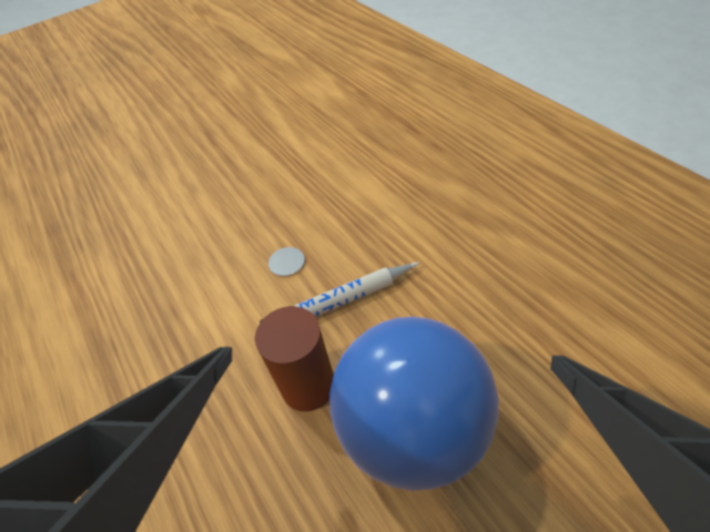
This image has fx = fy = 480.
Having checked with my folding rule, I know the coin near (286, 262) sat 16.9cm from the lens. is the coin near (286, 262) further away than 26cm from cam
No.
